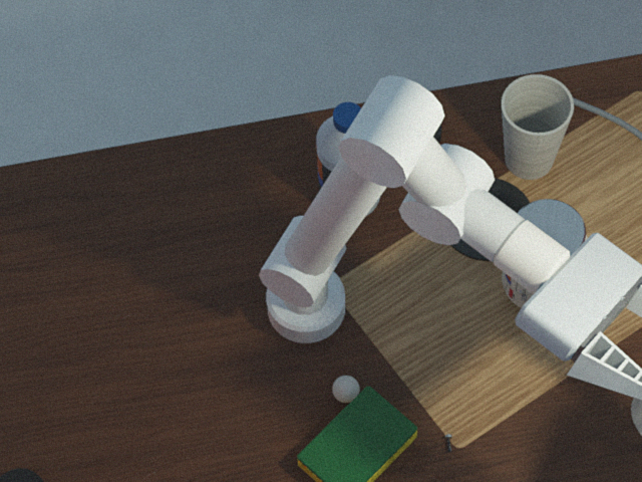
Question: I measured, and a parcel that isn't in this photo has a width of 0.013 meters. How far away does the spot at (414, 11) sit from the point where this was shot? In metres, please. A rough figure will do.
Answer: 3 meters

